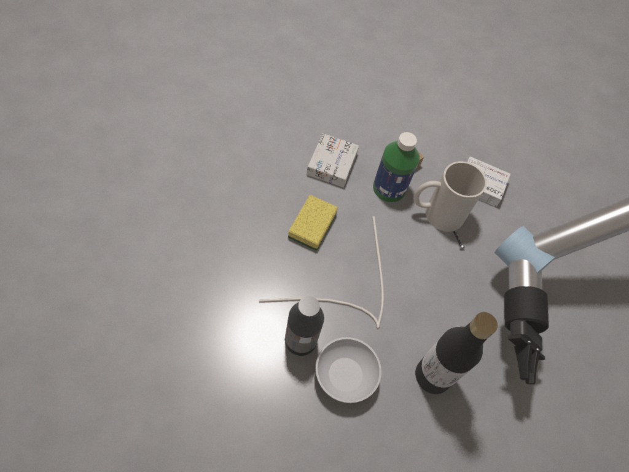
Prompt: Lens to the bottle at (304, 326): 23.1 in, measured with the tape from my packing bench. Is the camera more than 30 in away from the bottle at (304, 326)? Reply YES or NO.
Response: NO

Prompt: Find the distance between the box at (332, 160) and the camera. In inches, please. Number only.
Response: 30.5

